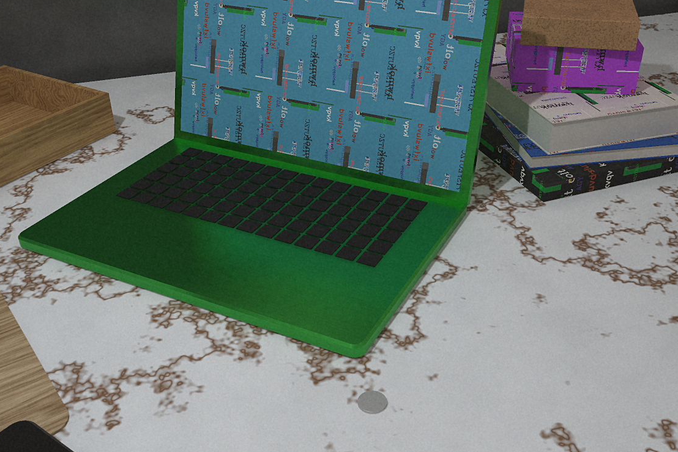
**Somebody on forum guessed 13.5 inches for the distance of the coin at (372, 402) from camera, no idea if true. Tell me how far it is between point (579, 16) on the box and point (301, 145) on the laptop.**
11.3 inches.

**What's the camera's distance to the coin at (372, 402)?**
18.6 inches.

